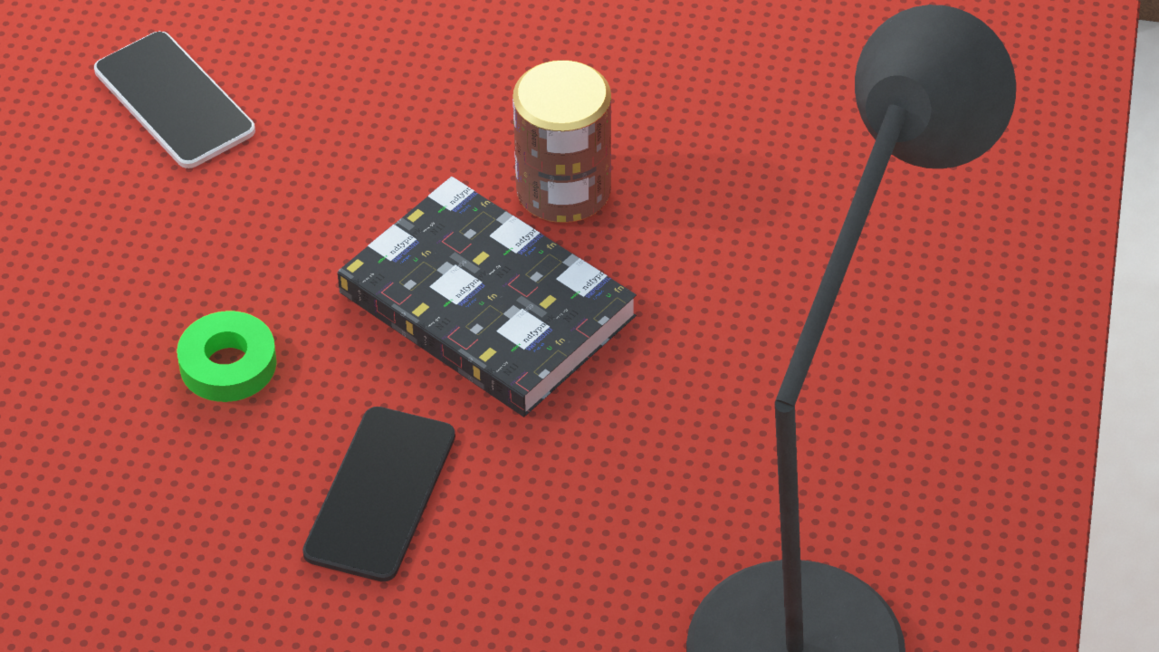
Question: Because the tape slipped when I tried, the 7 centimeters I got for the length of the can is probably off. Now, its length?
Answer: approx. 13 centimeters

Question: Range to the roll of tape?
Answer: approx. 218 centimeters

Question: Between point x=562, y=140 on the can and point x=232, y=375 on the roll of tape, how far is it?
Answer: approx. 30 centimeters

